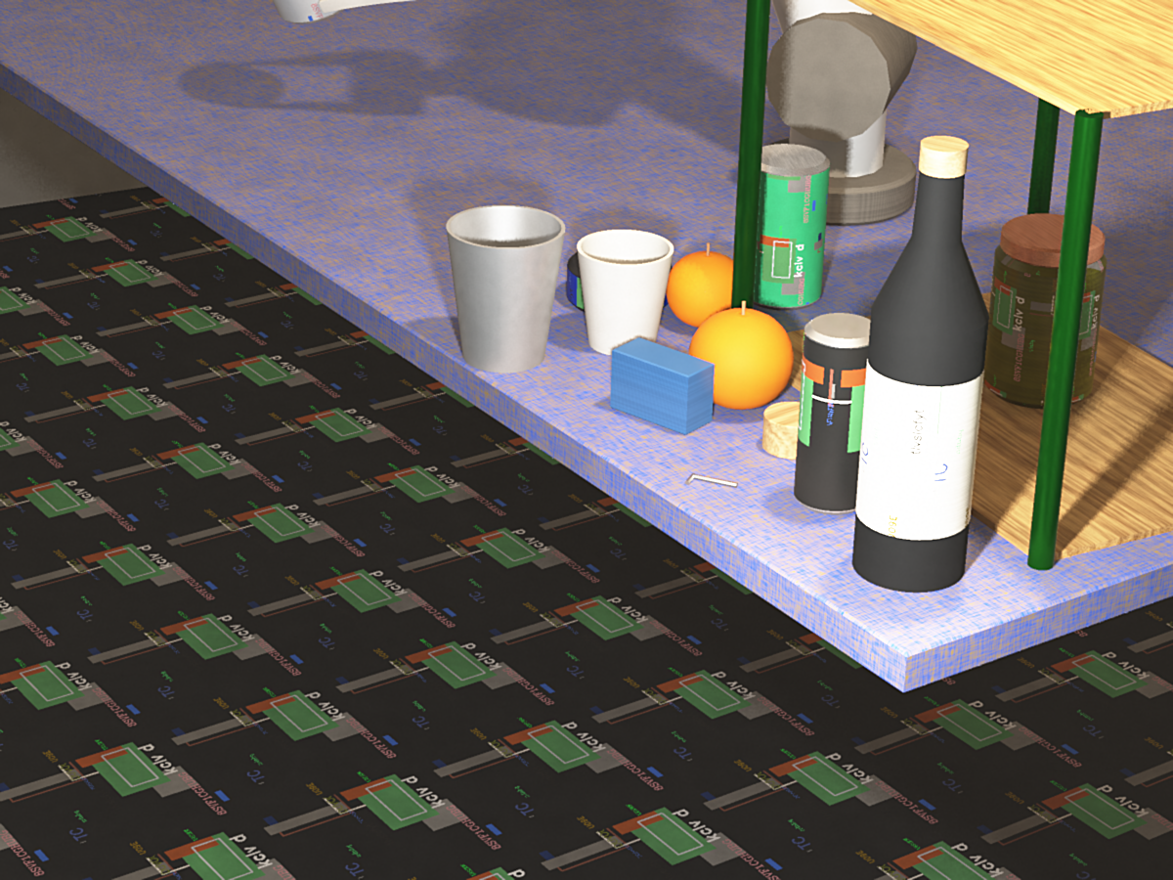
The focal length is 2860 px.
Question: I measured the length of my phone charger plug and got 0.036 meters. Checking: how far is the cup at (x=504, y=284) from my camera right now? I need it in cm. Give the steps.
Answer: Real span ≈ 13.2 cm
Edges: (505, 205), (505, 372)
Span in the image = 372 - 205 = 167 px
Distance = focal length * real span / span in the image = 2860 * 13.2 / 167 = 226.1 cm
